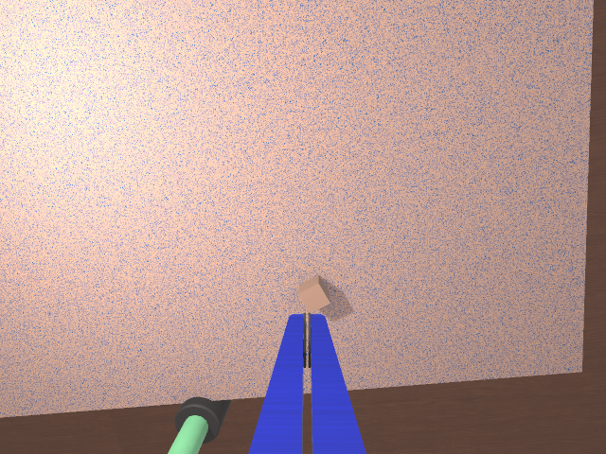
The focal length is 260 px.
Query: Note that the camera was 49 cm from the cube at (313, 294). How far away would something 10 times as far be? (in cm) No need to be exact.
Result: Going by the figure you gave, it's 490 cm.
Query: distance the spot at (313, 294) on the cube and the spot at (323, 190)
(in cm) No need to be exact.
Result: 20 cm
